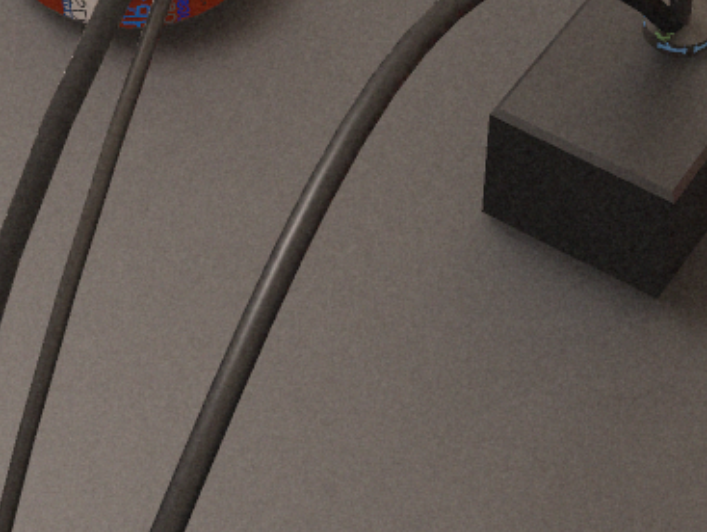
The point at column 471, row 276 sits 70cm from the camera.
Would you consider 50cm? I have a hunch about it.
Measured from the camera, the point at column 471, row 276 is 70cm away.
